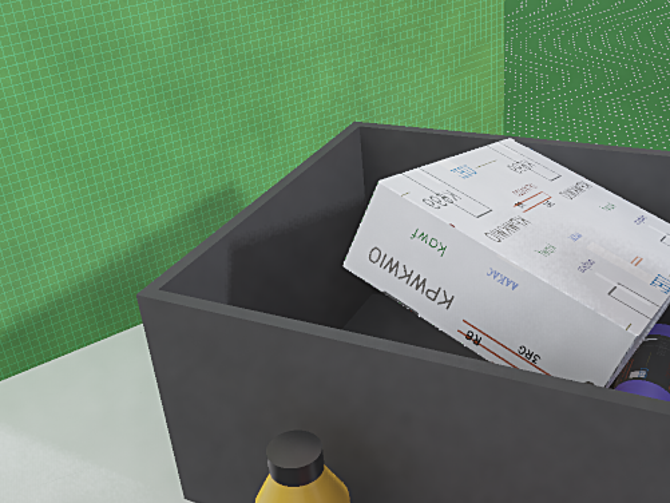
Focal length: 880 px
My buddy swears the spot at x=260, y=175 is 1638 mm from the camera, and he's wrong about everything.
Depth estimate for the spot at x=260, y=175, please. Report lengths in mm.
910 mm.
